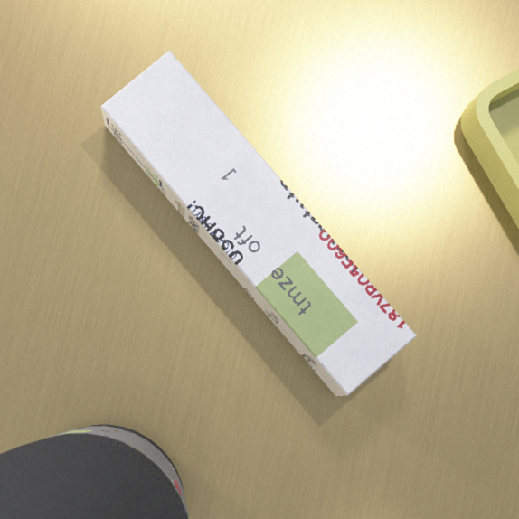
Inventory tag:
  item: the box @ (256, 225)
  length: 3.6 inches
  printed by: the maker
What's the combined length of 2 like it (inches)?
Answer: 7.2 inches
